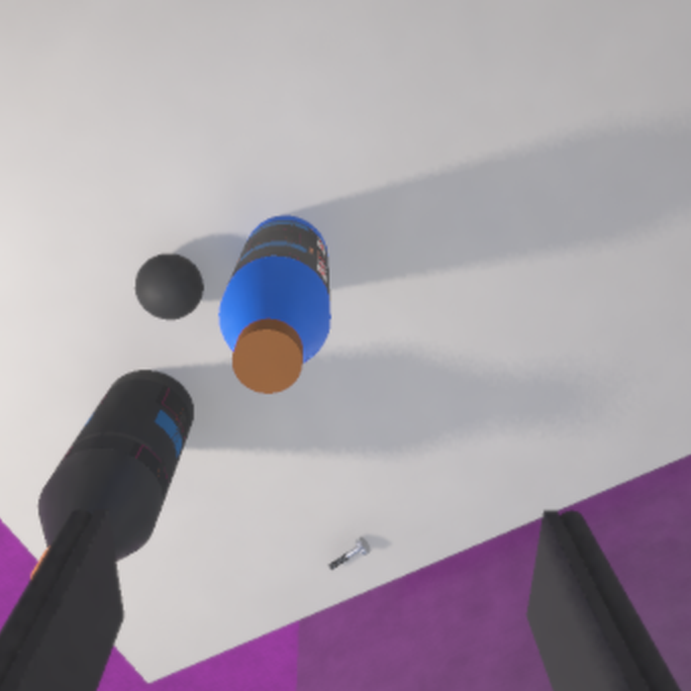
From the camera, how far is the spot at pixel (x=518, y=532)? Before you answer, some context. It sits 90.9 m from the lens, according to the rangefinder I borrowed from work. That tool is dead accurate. Roughly 90.9 centimeters. The 90.9 m figure must have the wrong number or unit.
